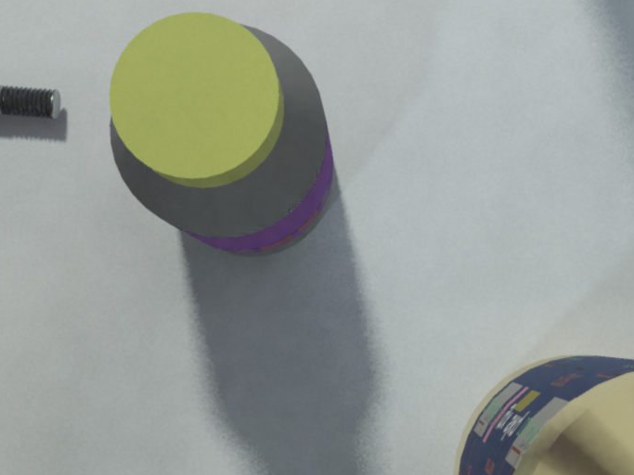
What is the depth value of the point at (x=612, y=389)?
7.3 inches
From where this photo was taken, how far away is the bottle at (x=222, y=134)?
7.9 inches
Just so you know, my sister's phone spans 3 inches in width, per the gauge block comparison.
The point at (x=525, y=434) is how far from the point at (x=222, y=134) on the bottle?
3.1 inches
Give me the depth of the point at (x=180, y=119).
7.9 inches
